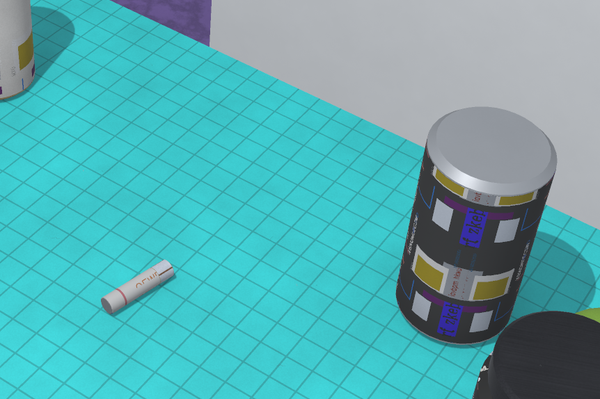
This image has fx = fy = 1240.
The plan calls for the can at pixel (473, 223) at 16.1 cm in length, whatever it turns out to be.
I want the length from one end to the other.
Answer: 13.2 cm
